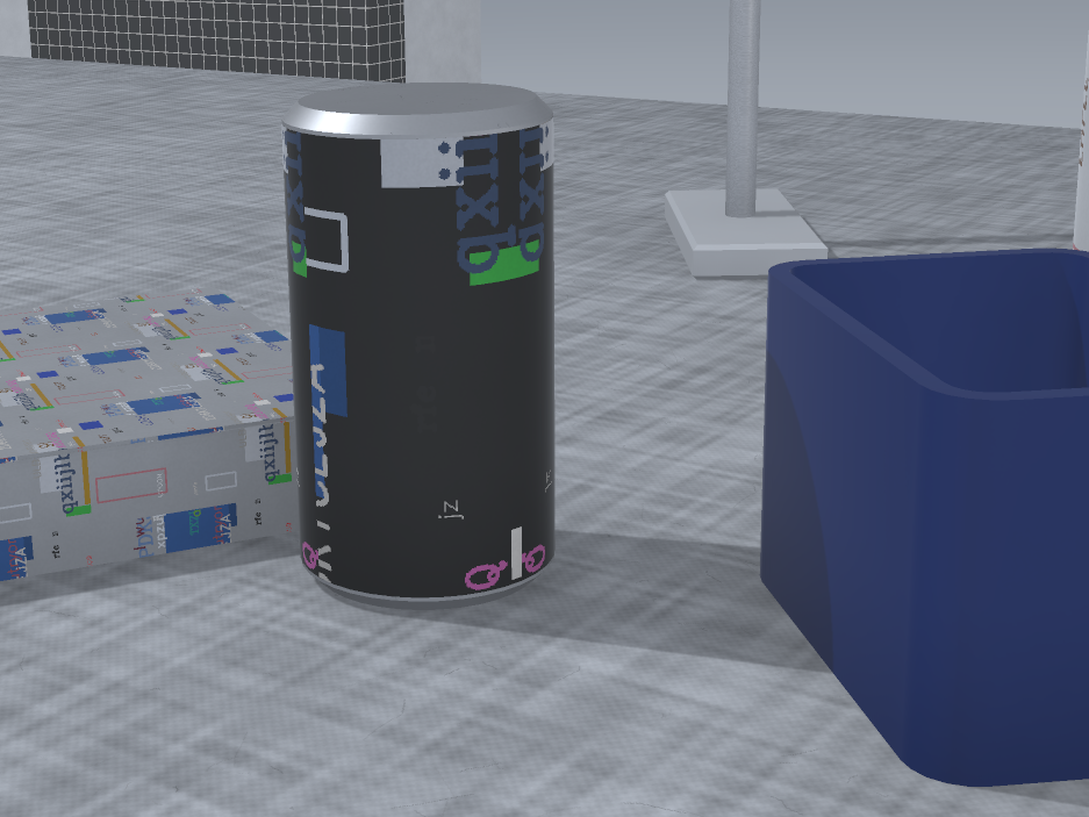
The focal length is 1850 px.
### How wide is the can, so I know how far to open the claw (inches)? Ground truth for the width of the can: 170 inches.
It looks closer to 2.5 inches, so I'd double-check that 170 inches.

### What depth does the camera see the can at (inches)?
About 17 inches.

